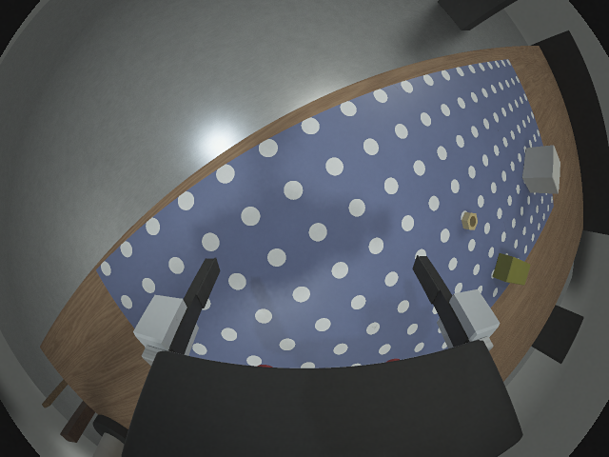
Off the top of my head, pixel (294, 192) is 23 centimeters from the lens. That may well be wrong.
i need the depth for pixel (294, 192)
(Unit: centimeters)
14.4 centimeters.
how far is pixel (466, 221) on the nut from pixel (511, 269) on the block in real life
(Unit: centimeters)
10.5 centimeters.
